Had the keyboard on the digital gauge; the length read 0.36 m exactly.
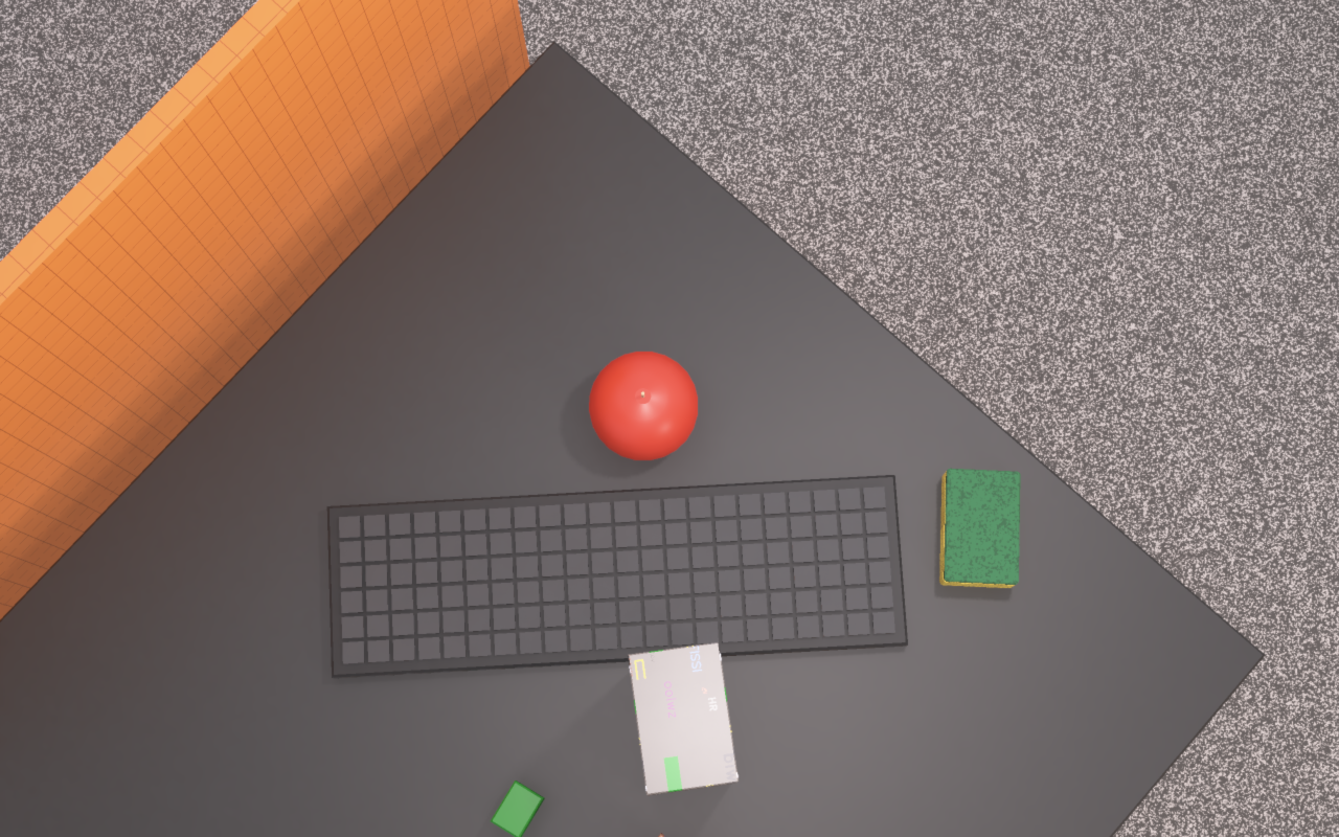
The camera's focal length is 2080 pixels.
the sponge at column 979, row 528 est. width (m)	0.05
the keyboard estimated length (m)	0.36
